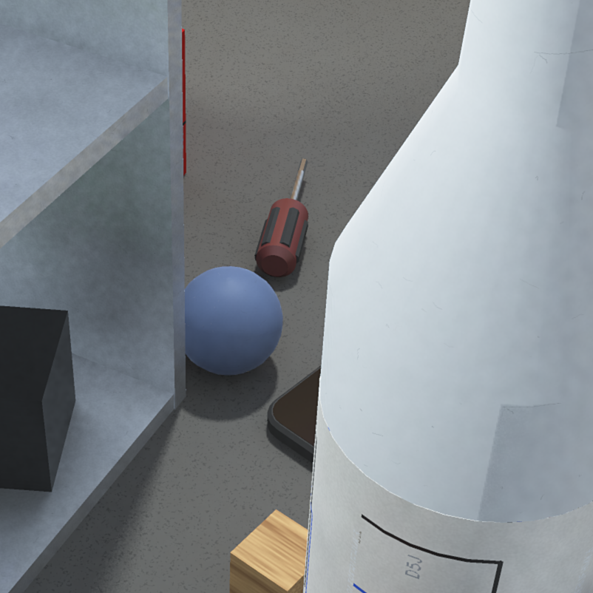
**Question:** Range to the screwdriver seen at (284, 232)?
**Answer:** roughly 57.3 cm

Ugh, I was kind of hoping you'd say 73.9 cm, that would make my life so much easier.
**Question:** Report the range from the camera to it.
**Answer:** roughly 57.3 cm

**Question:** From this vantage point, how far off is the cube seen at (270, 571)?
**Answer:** roughly 43 cm

